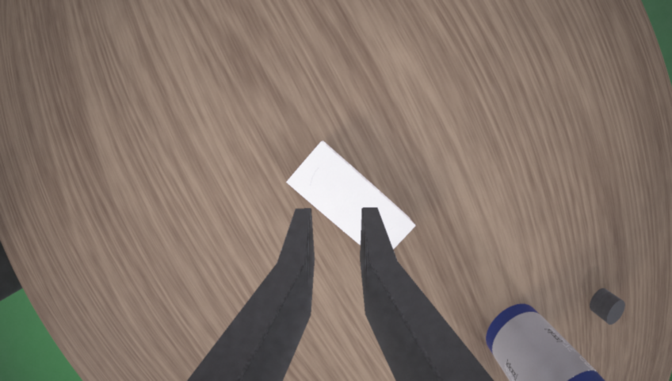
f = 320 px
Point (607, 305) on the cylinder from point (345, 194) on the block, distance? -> 262 mm
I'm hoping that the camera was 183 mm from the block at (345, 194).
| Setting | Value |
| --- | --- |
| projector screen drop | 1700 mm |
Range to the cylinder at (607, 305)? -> 205 mm
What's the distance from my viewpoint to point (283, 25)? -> 195 mm
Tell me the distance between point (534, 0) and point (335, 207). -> 222 mm
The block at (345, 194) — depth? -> 192 mm
